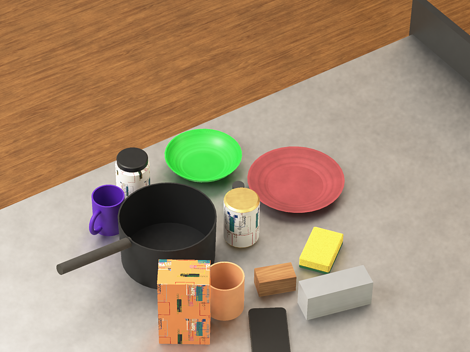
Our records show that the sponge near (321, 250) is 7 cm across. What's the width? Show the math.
Real size: about 7.0 cm (from the question)
No estimate is needed, so the answer is 7.0 cm.
